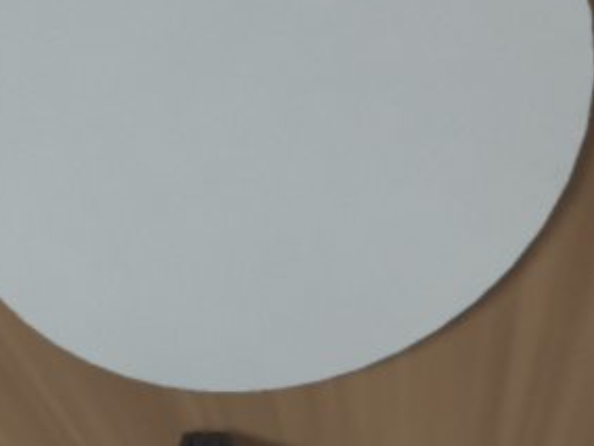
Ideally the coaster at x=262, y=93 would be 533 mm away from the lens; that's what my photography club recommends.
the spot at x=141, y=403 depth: 112 mm.
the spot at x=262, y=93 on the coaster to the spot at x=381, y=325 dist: 47 mm.
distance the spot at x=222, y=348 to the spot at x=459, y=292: 39 mm.
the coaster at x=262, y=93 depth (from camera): 74 mm.
